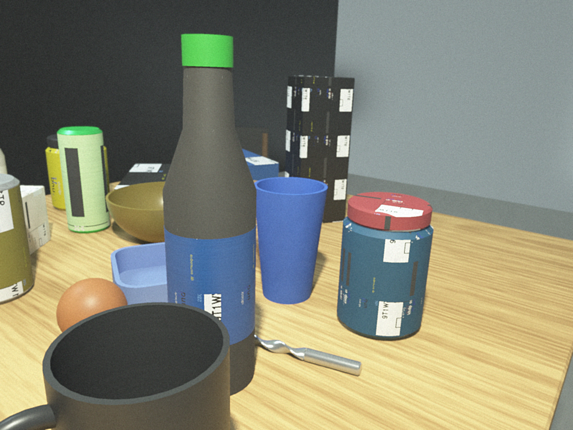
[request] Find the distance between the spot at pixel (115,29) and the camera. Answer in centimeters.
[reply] It's 368.7 cm away.
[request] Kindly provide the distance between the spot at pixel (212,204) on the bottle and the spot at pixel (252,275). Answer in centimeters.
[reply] roughly 6.2 cm
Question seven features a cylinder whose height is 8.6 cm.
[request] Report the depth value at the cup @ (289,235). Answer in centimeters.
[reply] The cup @ (289,235) sits about 41.6 cm away.
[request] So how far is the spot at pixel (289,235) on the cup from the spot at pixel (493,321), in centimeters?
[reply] Close to 20.3 cm.
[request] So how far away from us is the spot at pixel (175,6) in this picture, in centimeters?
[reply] Roughly 400.1 cm from the viewpoint.
